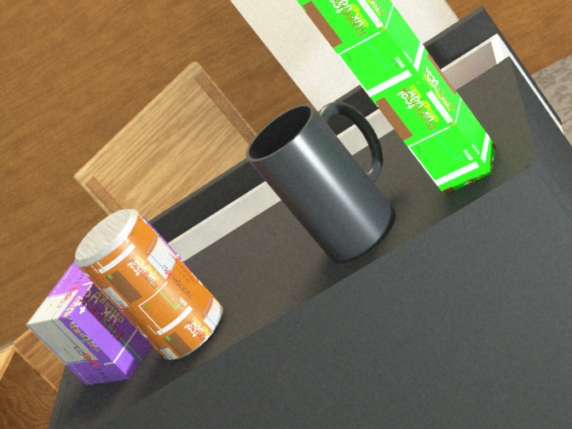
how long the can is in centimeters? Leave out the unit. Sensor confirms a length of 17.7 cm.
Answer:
17.7
